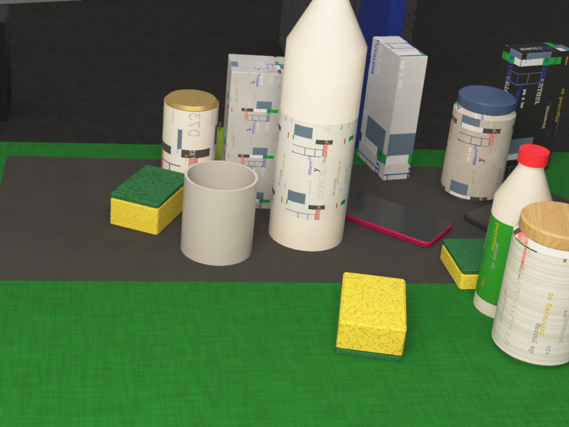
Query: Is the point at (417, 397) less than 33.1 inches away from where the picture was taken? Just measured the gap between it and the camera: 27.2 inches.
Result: Yes.
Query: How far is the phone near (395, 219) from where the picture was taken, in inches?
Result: 36
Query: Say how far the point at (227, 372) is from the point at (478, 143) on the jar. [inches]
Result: 14.7
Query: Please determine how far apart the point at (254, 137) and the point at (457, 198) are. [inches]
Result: 8.5
